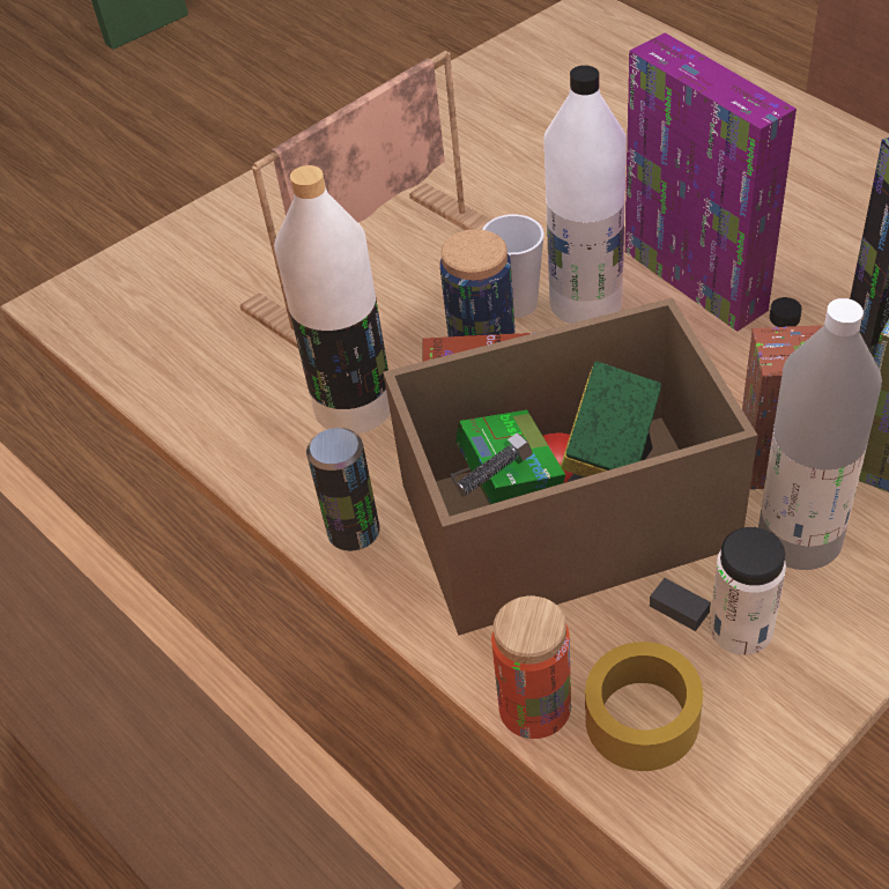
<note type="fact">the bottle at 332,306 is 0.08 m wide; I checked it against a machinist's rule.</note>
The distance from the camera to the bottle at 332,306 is 1.19 m.
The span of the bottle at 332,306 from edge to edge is 0.08 m.
